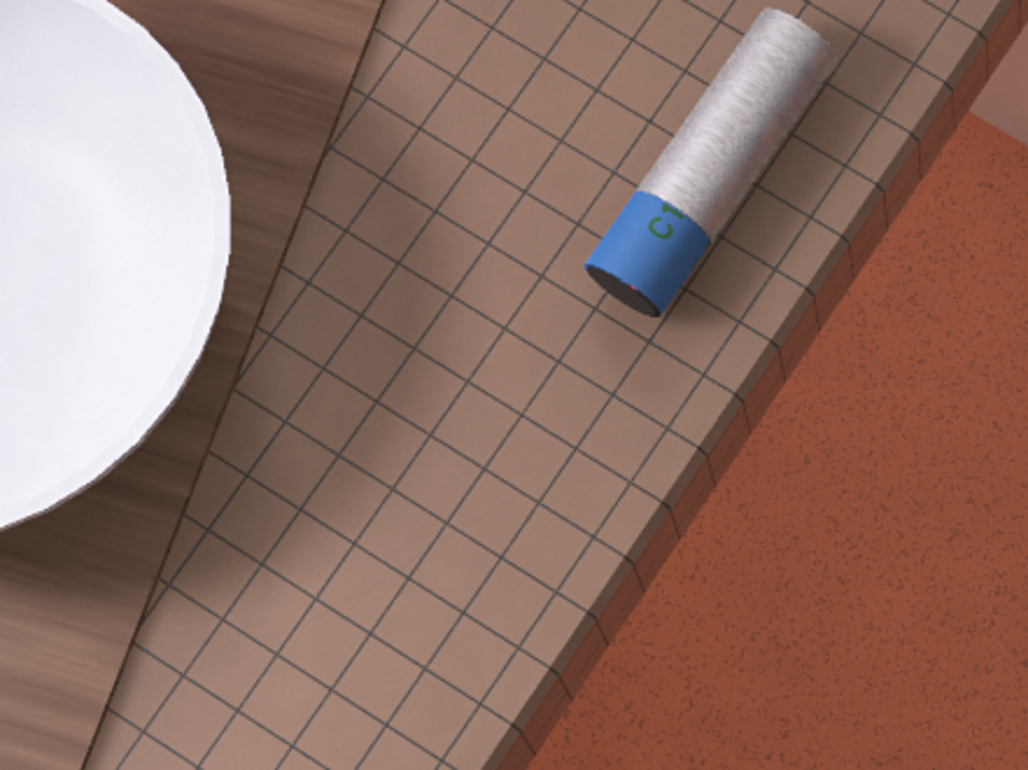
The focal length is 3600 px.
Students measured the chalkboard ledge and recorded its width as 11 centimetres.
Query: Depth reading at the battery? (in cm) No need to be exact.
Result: Approximately 72 centimetres
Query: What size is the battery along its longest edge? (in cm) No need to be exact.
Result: Approximately 7 centimetres
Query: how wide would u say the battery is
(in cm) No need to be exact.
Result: Approximately 2 centimetres
